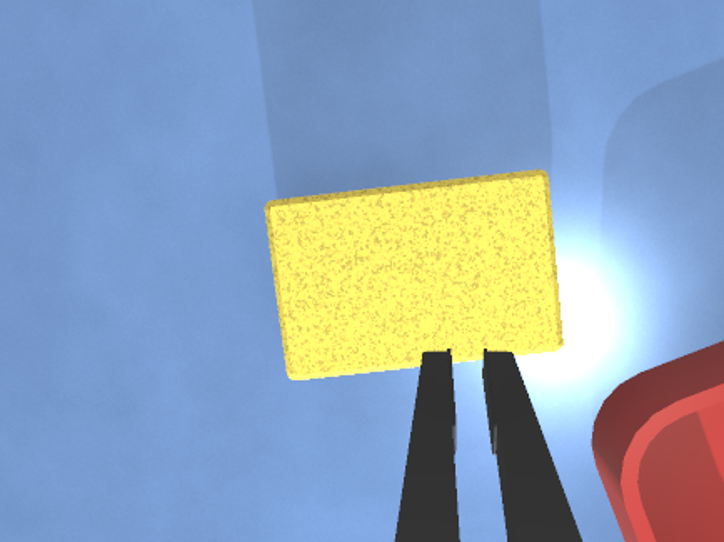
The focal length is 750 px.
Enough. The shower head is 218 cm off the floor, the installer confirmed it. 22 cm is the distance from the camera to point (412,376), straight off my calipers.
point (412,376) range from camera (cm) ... 22
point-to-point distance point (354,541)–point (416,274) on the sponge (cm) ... 8.8
